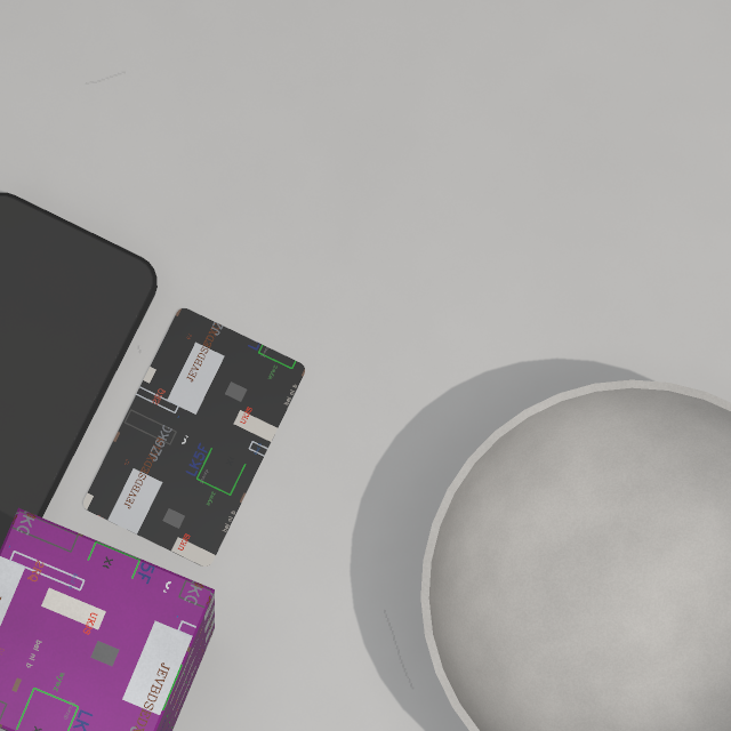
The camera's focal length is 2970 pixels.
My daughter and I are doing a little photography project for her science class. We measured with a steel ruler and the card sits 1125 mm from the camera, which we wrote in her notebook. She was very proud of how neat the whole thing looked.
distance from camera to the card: 1125 mm
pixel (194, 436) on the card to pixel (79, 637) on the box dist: 210 mm
